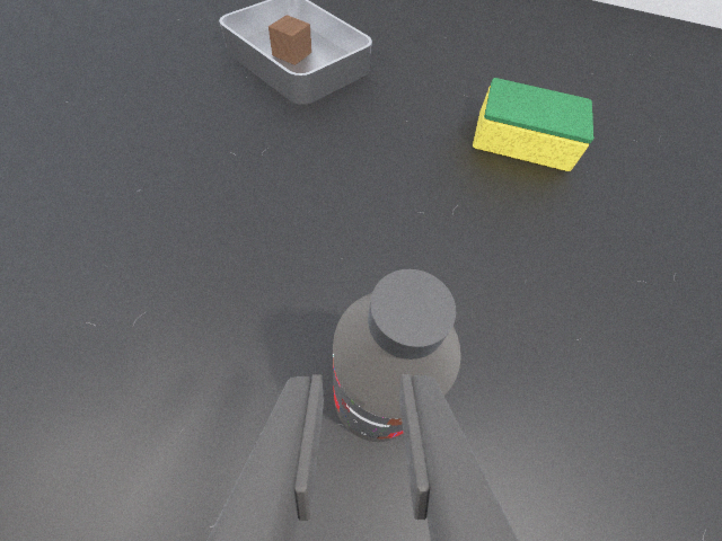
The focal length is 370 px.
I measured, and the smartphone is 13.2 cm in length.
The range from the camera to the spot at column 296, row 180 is 33.5 cm.
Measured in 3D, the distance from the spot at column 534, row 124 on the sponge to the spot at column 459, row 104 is 10.3 cm.
